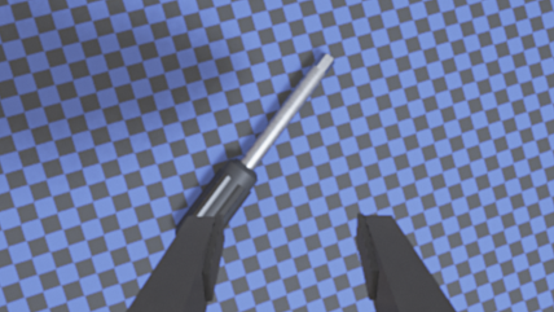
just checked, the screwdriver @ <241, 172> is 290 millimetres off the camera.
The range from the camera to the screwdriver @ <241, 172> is 290 millimetres.
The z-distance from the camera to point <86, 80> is 300 millimetres.
